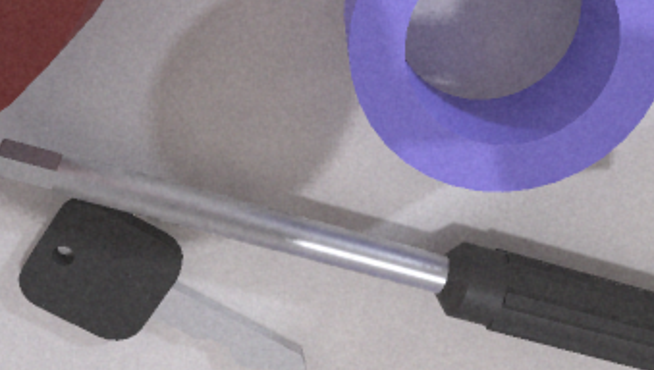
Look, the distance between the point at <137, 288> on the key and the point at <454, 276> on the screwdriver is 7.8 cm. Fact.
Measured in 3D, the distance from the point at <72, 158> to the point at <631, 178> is 13.4 cm.
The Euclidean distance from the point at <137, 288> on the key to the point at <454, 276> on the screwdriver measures 7.8 cm.
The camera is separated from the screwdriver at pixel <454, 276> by 19.6 cm.
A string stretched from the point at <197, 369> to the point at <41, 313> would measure 4.3 cm.
